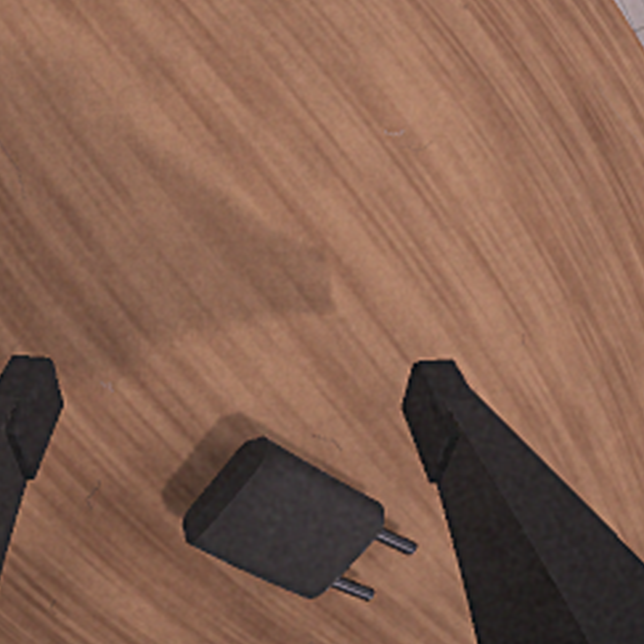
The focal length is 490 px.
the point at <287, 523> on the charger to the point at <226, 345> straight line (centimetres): 5
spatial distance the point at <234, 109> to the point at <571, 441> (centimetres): 15
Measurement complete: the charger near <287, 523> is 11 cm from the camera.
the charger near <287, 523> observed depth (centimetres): 11
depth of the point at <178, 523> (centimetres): 12
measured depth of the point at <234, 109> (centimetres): 10
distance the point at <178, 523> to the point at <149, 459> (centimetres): 2
